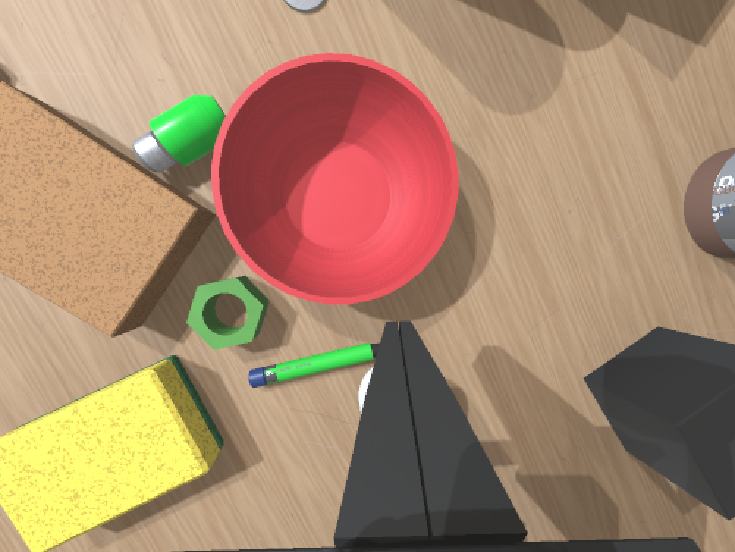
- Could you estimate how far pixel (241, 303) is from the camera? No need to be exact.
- 0.18 metres.
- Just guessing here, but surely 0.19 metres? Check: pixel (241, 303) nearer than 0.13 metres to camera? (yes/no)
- No.
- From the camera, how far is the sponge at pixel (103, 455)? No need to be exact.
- 0.15 metres.
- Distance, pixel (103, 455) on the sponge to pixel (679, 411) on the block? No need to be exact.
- 0.26 metres.
